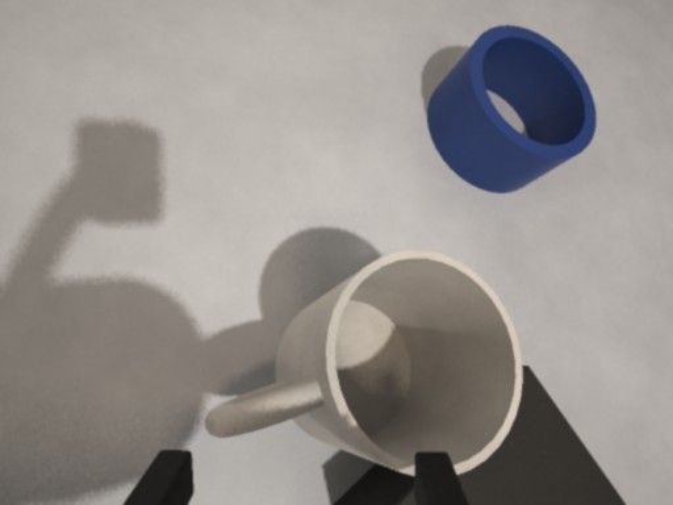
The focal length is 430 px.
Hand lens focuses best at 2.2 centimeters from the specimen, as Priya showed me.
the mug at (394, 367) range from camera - 22.6 centimeters
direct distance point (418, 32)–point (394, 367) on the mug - 23.8 centimeters
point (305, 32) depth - 27.7 centimeters
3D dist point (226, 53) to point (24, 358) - 19 centimeters
